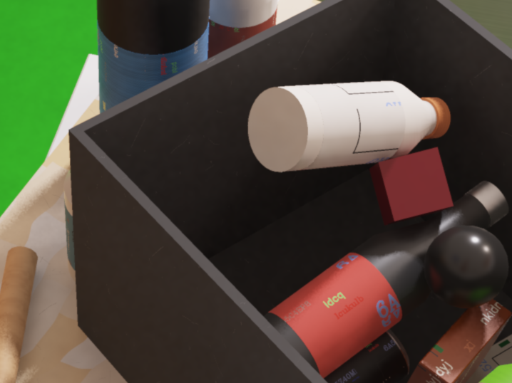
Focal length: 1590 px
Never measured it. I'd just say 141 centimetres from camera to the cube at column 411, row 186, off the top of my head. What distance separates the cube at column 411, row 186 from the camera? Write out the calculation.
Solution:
Physical span ≈ 5.0 cm
Opposite edges: (376, 195), (445, 177)
Span in pixels = √((445 - 376)² + (195 - 177)²) = 71 px
Distance = focal length × physical span / span in pixels = 1590 × 5.0 / 71 = 112.0 cm
